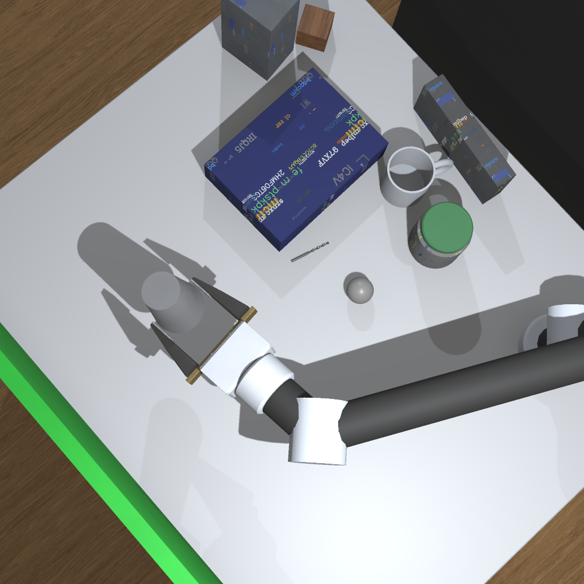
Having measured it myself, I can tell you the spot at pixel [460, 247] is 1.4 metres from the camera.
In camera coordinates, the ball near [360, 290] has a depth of 1.4 metres.
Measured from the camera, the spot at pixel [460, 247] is 1.4 metres away.
